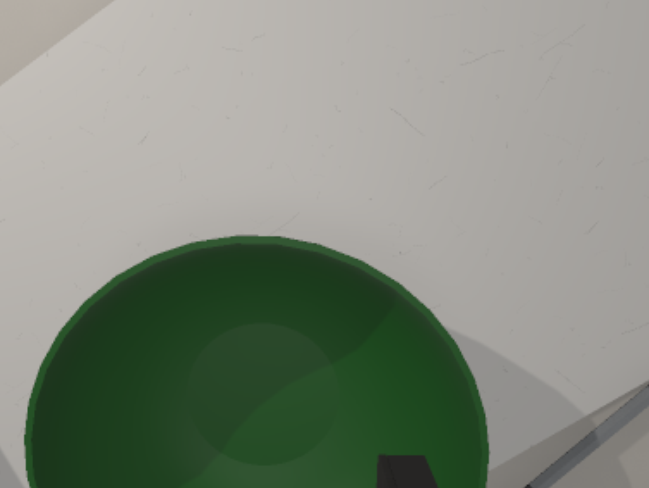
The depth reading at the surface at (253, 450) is 34.4 centimeters.
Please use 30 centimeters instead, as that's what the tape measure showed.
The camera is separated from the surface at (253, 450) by 30 centimeters.
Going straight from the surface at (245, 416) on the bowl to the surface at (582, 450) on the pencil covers 15 centimeters.
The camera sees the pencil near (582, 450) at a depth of 30.2 centimeters.
